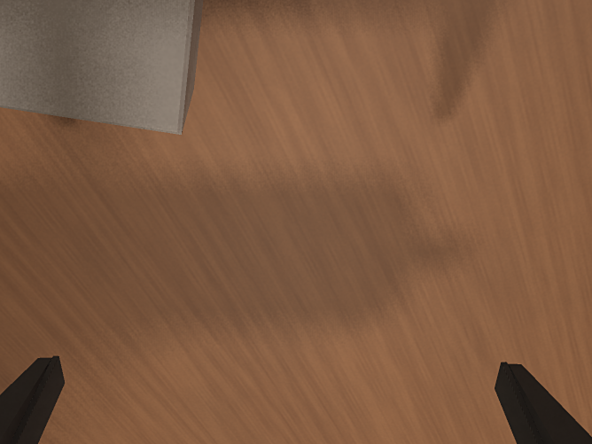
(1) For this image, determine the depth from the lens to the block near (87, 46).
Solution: About 97 mm.
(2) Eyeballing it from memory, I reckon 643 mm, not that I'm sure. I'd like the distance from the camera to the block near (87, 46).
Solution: About 97 mm.
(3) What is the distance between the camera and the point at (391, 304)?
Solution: About 162 mm.
